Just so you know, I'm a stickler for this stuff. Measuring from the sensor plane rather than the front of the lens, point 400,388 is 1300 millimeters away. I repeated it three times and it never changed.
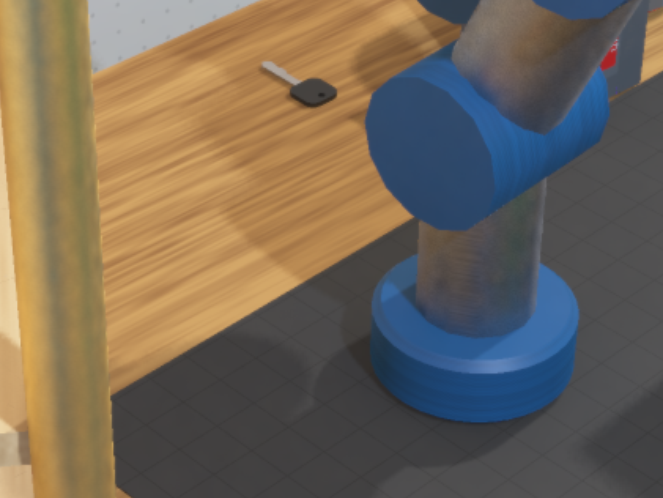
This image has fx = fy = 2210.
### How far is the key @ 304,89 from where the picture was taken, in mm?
Roughly 1582 millimeters.

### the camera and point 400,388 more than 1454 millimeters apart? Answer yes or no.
No.

